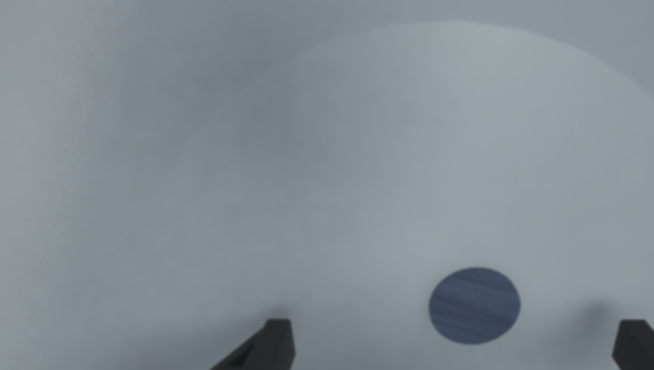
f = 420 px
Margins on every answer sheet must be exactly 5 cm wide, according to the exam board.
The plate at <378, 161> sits 9 cm from the camera.
